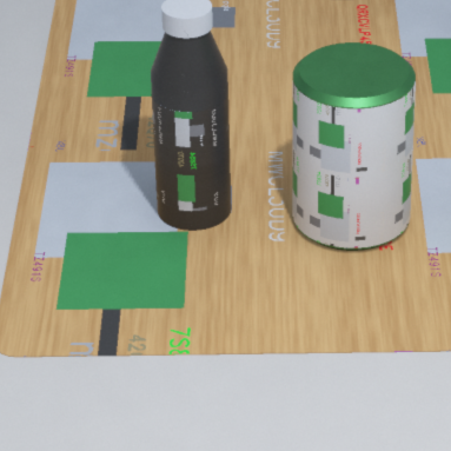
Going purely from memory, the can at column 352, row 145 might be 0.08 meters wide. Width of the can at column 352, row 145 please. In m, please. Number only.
0.073
